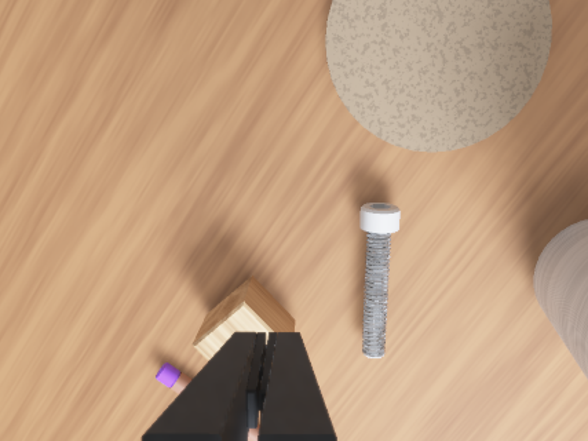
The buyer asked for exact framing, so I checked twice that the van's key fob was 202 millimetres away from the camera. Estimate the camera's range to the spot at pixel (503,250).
245 millimetres
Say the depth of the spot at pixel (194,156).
240 millimetres
